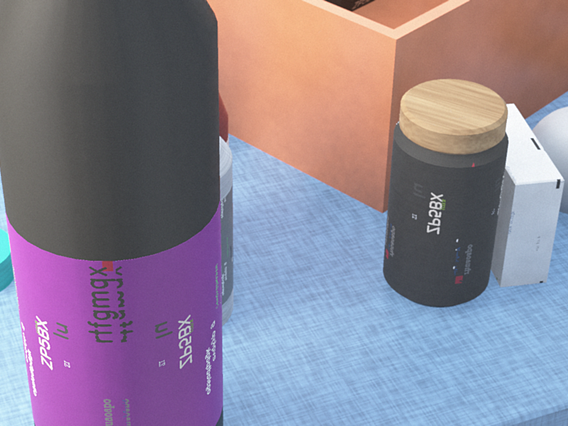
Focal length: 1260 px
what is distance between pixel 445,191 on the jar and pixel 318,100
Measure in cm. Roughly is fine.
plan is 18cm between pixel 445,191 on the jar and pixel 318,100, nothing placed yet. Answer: 15
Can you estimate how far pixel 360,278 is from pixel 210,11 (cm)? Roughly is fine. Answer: 29
